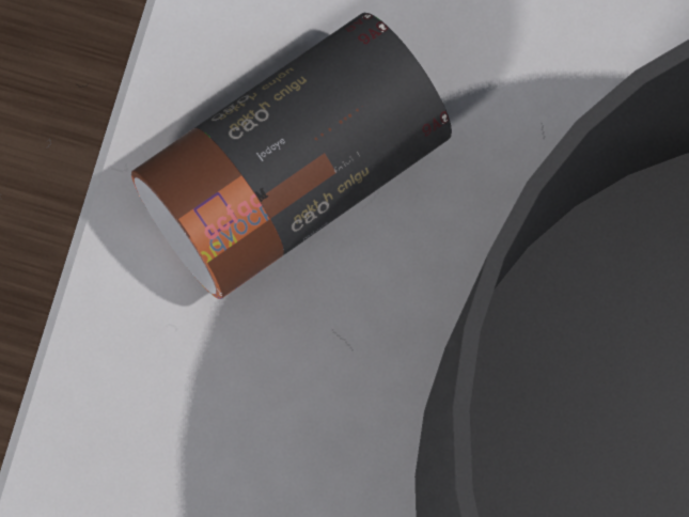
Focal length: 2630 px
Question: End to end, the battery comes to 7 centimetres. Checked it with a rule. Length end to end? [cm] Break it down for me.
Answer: Actual size ≈ 7.0 cm (as stated)
No estimate is needed, so the answer is 7.0 cm.
